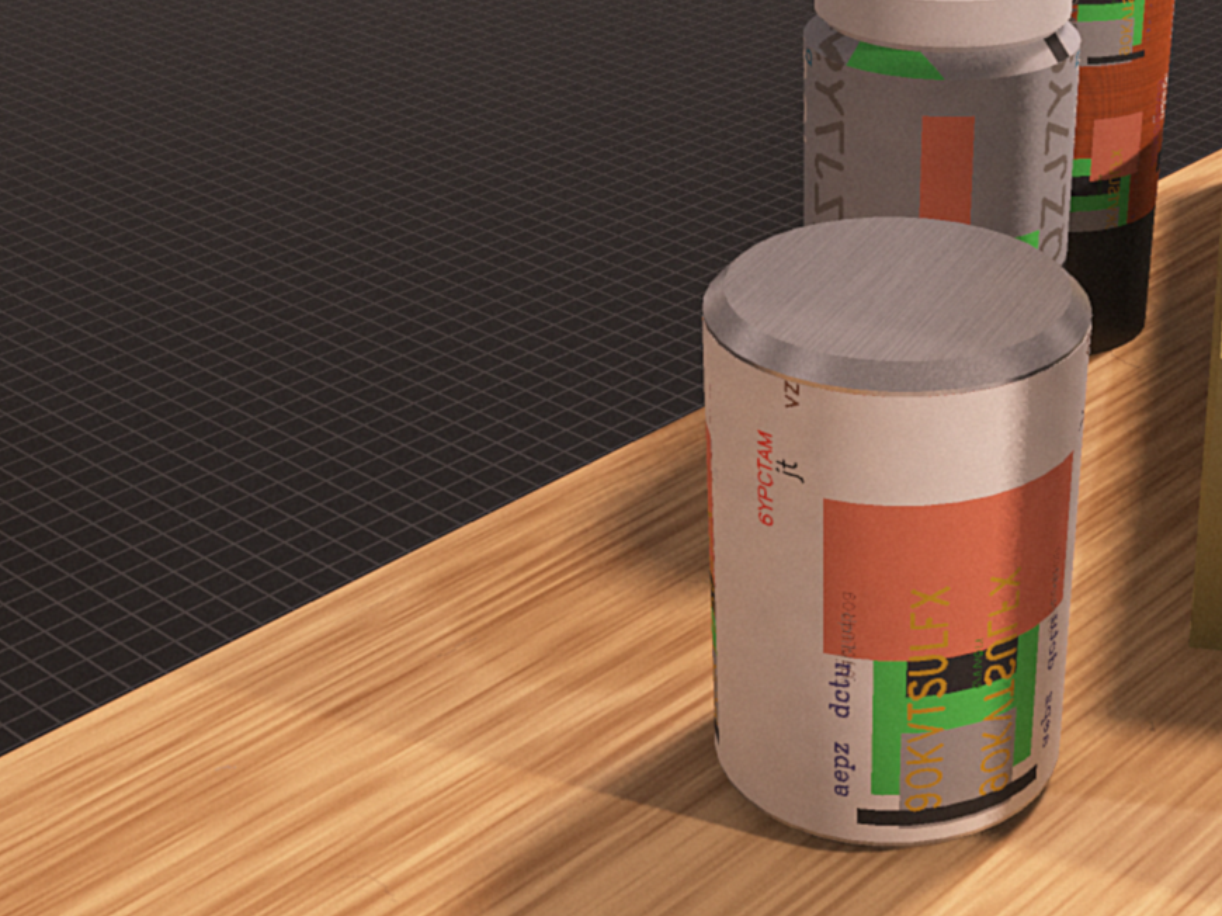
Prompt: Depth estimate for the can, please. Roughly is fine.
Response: 38 centimeters.

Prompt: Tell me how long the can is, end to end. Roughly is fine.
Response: 13 centimeters.

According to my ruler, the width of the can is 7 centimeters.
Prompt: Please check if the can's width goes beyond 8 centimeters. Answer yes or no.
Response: No.

